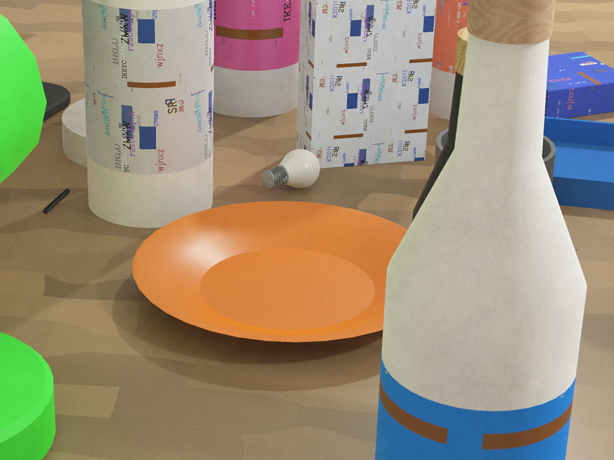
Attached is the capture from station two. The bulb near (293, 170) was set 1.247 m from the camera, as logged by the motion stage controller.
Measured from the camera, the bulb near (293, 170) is 1.247 m away.
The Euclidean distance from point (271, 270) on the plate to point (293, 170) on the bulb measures 0.151 m.
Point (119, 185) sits 1.178 m from the camera.
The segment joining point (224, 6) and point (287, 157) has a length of 0.194 m.
